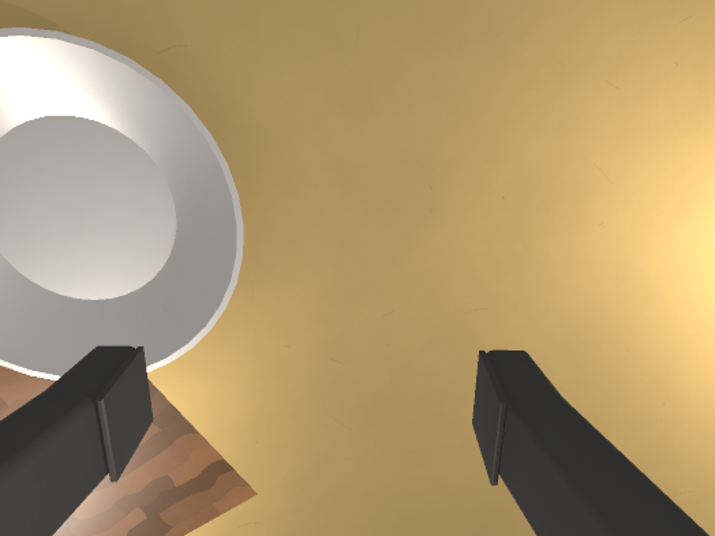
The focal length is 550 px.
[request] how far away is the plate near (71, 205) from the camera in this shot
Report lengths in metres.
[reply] 0.261
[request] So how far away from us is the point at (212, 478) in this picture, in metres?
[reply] 0.329
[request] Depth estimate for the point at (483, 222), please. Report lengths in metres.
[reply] 0.276
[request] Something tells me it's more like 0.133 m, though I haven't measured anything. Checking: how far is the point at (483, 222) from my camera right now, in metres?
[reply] 0.276
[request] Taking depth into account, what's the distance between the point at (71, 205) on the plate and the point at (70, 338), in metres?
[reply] 0.067
